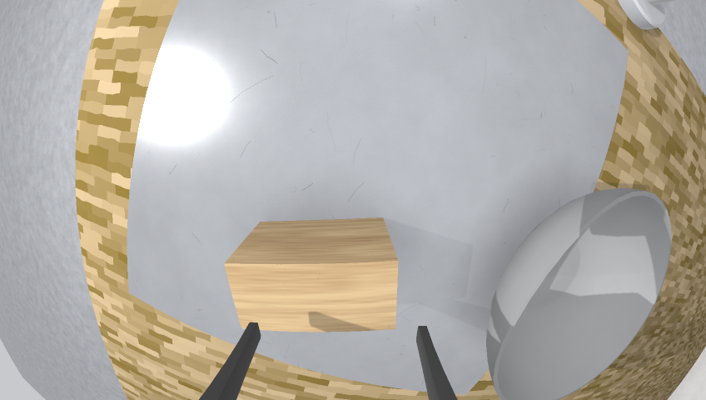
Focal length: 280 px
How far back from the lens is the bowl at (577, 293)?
about 205 millimeters
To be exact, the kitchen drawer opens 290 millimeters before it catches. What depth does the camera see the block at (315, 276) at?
about 130 millimeters
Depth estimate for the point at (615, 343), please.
about 157 millimeters
